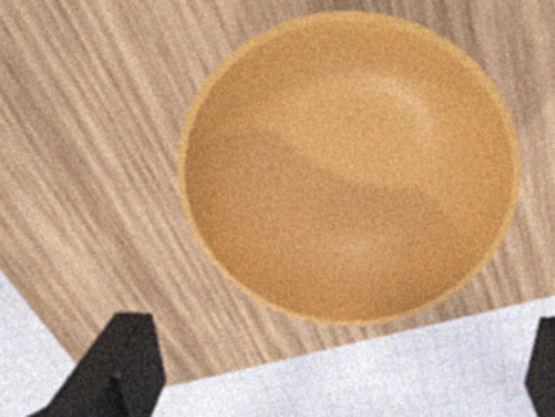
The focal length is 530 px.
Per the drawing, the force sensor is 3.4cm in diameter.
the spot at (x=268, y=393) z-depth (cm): 31.8
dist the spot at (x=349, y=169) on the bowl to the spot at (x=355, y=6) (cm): 6.7
